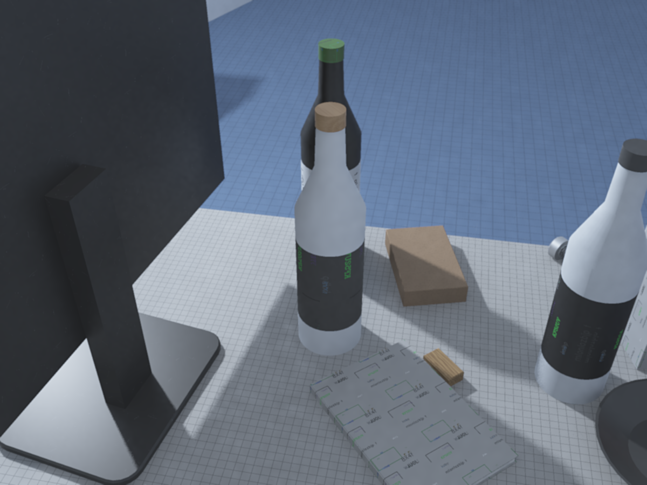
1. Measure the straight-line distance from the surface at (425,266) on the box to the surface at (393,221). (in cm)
about 142.5 cm
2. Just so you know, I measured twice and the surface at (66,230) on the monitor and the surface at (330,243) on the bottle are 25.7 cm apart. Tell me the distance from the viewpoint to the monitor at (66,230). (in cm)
about 61.4 cm
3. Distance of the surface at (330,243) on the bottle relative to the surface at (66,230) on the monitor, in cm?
25.7 cm
